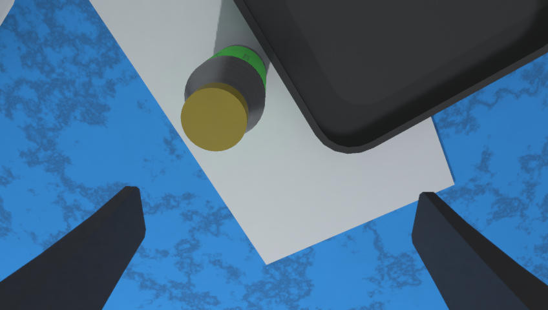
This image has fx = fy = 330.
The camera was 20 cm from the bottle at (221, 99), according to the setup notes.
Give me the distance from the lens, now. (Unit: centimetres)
20
